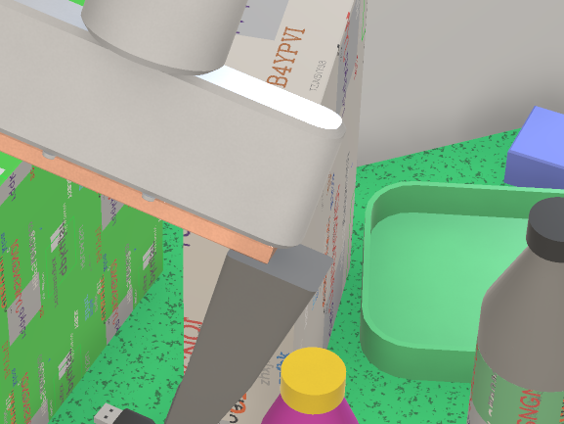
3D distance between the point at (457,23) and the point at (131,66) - 24.5 inches
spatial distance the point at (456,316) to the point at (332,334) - 2.8 inches
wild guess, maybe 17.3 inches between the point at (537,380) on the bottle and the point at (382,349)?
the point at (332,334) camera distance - 47 inches
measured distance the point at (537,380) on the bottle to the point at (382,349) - 6.9 inches
